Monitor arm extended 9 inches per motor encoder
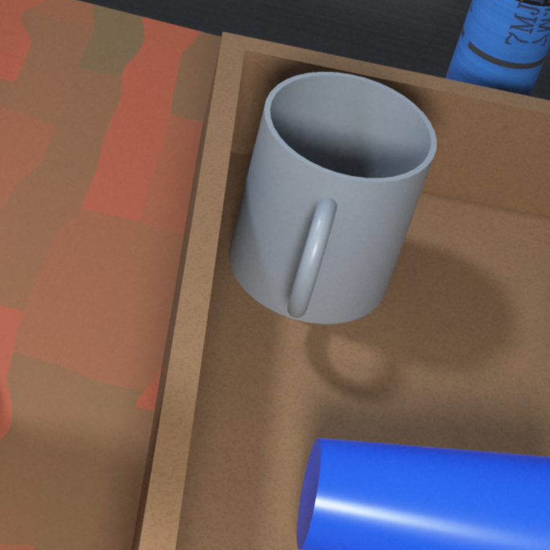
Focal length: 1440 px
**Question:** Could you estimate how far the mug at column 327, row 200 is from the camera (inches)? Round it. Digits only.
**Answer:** 28

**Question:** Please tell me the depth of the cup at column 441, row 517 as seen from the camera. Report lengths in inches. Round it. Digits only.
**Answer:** 24

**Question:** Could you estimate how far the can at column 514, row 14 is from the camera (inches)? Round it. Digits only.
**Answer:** 33

